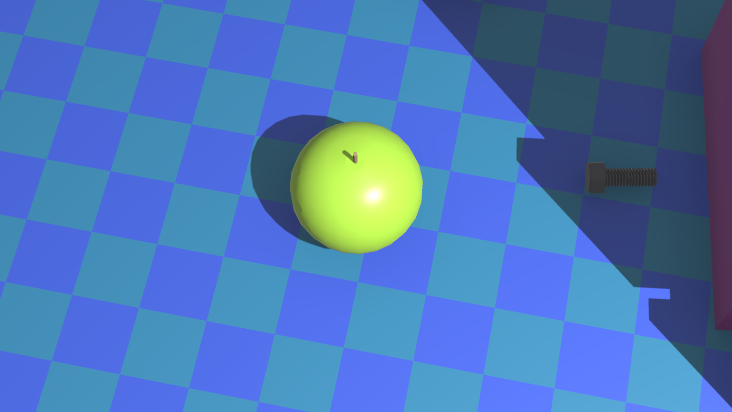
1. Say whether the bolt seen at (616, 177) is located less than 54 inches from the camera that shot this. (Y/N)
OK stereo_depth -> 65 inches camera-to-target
N.
